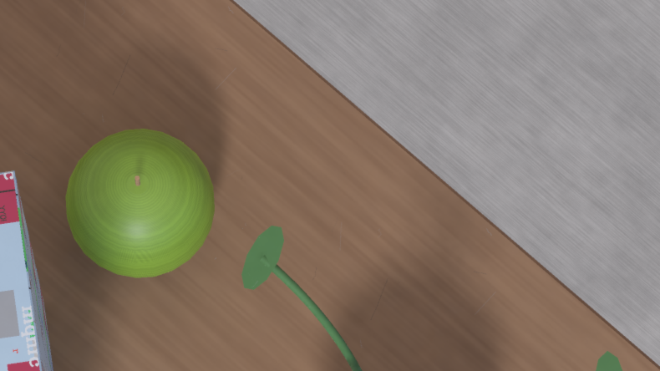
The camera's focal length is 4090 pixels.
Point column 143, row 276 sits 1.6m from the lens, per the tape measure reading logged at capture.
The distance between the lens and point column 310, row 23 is 2.25m.
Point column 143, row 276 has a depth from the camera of 1.6m.
